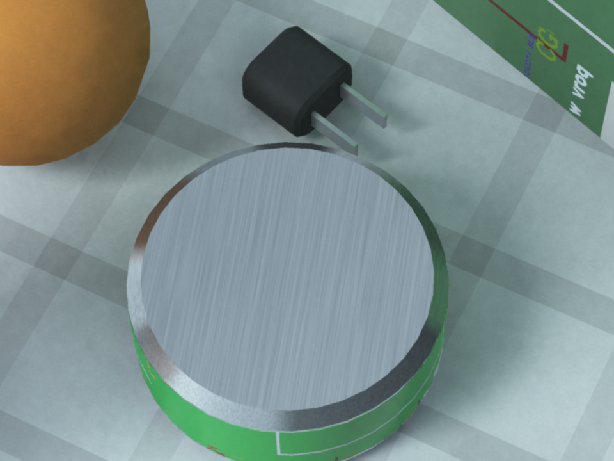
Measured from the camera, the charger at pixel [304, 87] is 63 cm away.
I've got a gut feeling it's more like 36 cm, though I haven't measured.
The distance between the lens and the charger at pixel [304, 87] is 63 cm.
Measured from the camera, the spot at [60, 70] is 59 cm away.
